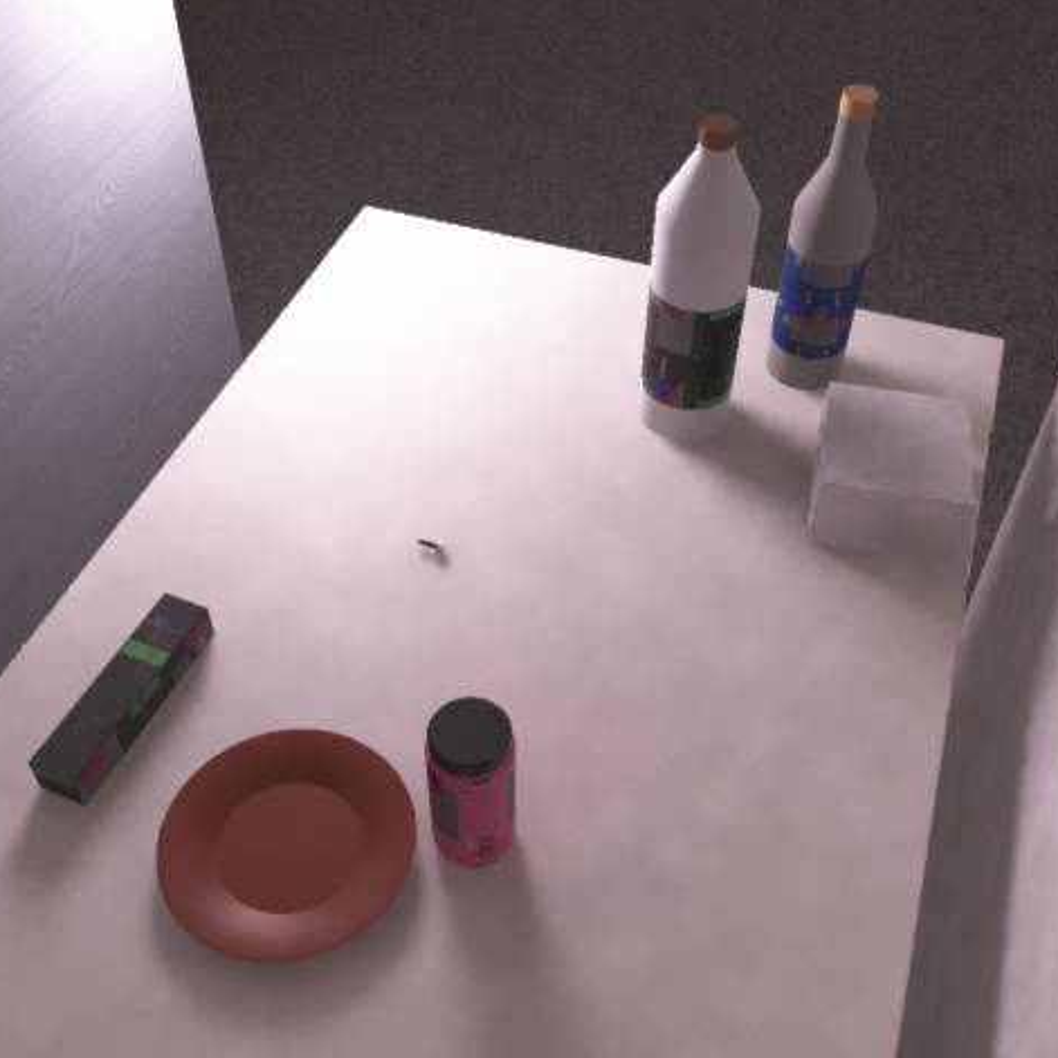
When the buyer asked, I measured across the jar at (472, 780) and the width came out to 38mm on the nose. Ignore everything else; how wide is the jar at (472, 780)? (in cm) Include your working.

Physical size = 3.8 cm, as given
There's nothing to calculate: the width is 3.8 cm.
